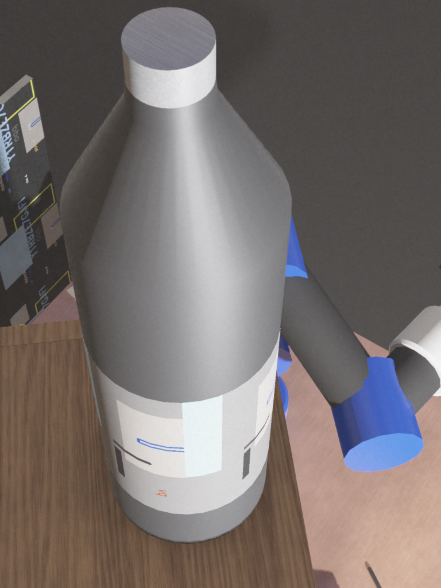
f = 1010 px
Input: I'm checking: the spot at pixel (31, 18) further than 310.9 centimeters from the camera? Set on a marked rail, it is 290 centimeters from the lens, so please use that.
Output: No.
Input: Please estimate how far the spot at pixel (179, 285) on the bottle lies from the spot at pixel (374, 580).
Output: 85.5 centimeters.
